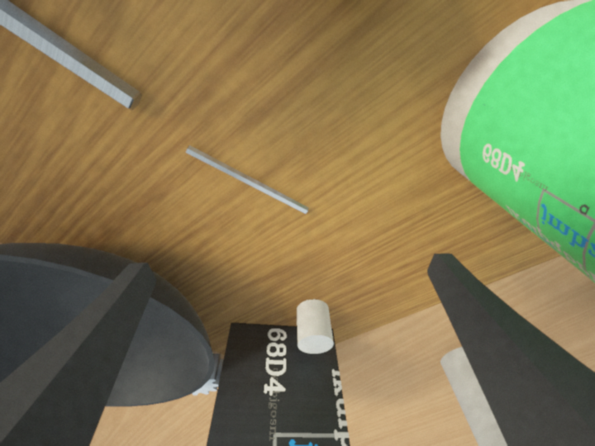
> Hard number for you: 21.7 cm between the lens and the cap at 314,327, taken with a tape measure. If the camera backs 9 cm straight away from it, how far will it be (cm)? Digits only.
30.7
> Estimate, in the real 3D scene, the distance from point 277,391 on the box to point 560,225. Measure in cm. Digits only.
21.8
